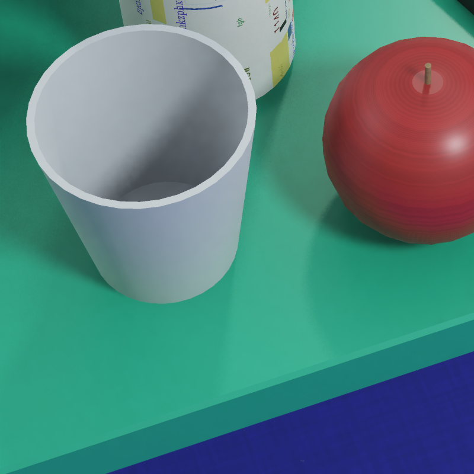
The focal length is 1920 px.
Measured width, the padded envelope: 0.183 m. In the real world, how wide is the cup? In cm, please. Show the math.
Depth ≈ 71.2 cm
Edge pixels: (64, 210), (255, 103)
Apparent size = √((255 − 64)² + (210 − 103)²) = 219 px
Real size = depth × apparent size / focal length = 71.2 × 219 / 1920 = 8.1 cm
